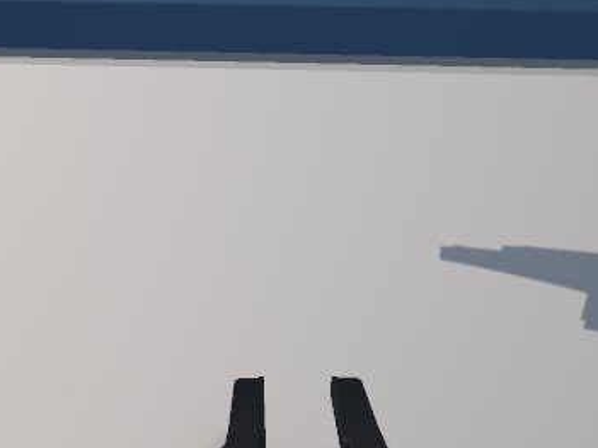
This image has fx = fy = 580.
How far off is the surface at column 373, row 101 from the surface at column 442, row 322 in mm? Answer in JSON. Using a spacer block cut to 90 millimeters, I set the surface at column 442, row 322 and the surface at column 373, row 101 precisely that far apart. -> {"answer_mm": 90}
